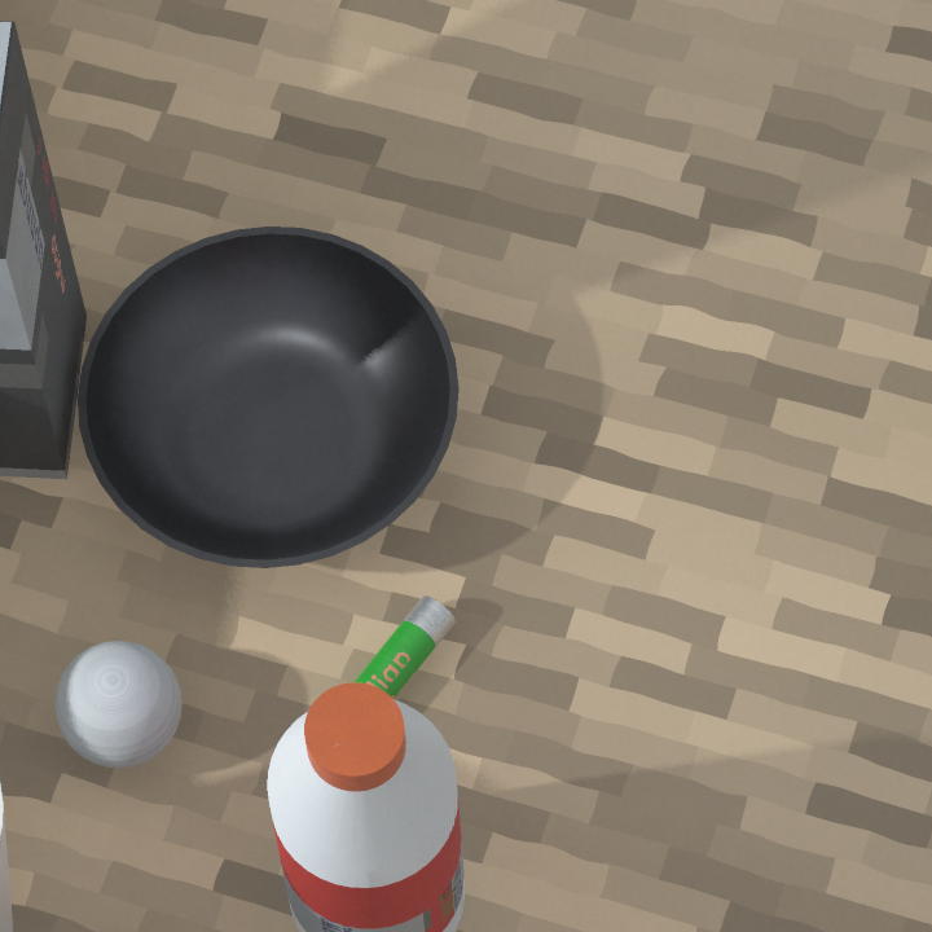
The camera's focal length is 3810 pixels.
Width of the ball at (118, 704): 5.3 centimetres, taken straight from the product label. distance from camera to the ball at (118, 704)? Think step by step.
Actual size ≈ 5.3 cm, as given
Endpoints: (73, 660), (162, 748)
Size in pixels = √((162 − 73)² + (748 − 660)²) = 125 px
Distance = focal length × actual size ÷ size in pixels = 3810 × 5.3 ÷ 125 = 161.5 cm
